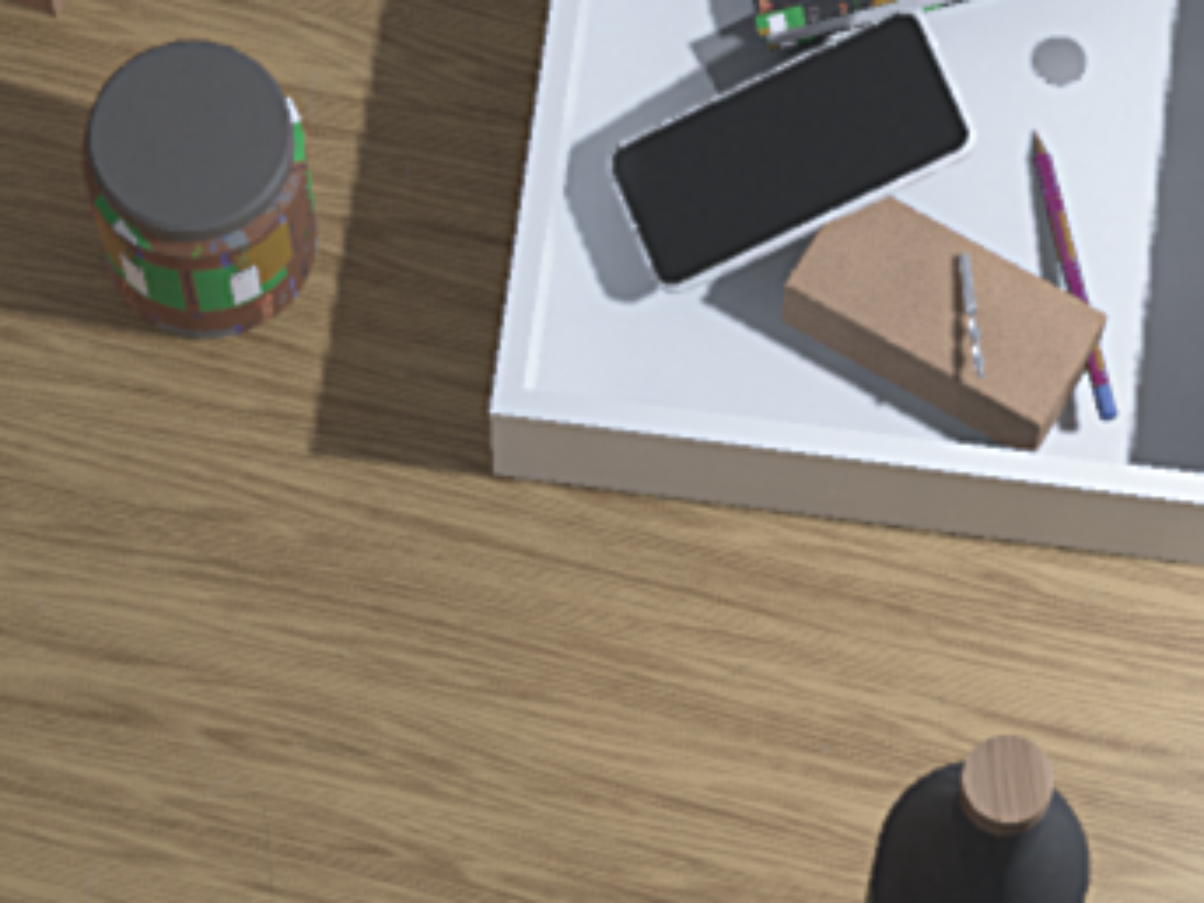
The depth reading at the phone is 6.5 ft.
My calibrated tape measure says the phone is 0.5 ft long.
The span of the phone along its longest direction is 0.5 ft.
